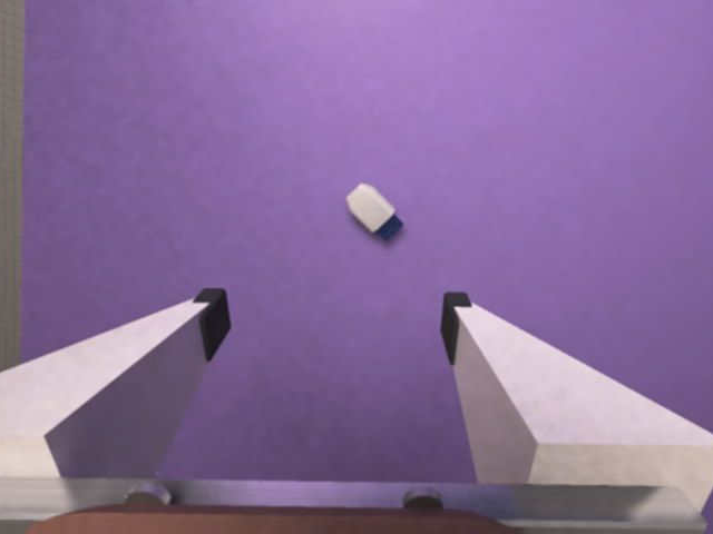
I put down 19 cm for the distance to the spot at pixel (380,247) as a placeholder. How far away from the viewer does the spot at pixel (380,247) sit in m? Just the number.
0.232

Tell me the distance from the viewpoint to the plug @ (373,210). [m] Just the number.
0.213

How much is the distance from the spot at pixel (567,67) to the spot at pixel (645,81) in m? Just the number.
0.04

